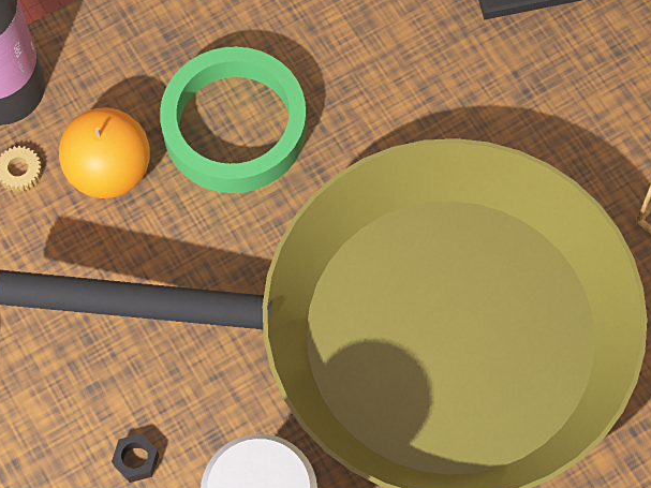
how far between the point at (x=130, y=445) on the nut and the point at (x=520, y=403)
approx. 24.9 centimeters
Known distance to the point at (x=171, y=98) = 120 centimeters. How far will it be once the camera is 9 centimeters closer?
111 centimeters
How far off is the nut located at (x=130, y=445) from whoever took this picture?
approx. 113 centimeters
